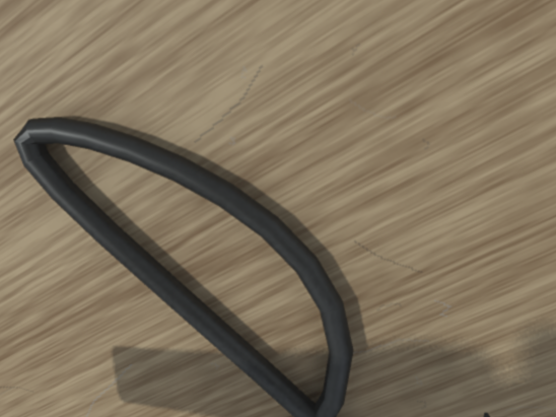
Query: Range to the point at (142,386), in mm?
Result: ~114 mm
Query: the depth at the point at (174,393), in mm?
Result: ~113 mm
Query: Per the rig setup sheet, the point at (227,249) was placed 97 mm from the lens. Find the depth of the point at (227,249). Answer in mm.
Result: 97 mm
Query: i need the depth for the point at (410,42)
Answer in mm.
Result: ~78 mm
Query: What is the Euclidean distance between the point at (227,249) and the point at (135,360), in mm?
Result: ~41 mm
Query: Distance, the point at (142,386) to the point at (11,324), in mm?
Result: ~38 mm
